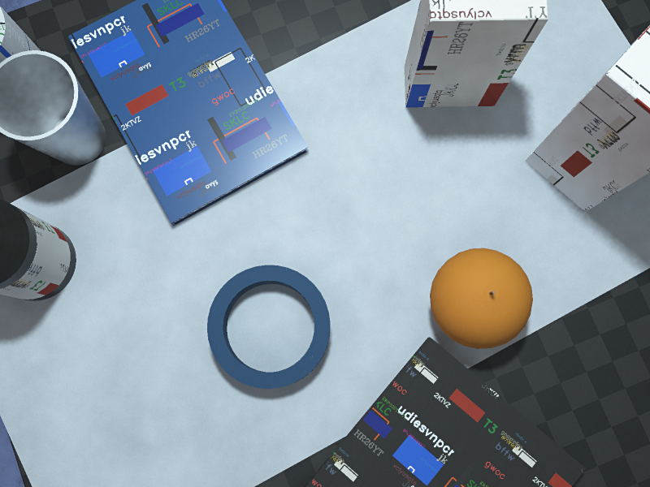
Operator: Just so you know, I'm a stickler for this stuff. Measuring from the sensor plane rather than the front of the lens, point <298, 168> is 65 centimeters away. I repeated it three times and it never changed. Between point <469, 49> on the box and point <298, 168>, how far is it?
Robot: Roughly 18.8 centimeters.
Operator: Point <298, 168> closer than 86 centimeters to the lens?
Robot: Yes.
